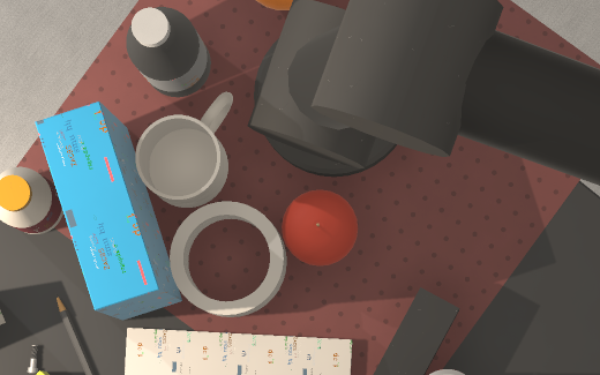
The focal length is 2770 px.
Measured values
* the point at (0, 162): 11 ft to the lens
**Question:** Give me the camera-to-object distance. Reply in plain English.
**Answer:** Seen from the camera, the point at (0, 162) lies at a depth of 11 ft.

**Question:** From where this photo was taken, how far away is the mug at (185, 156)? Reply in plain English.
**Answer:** The camera sees the mug at (185, 156) at a depth of 8 ft.

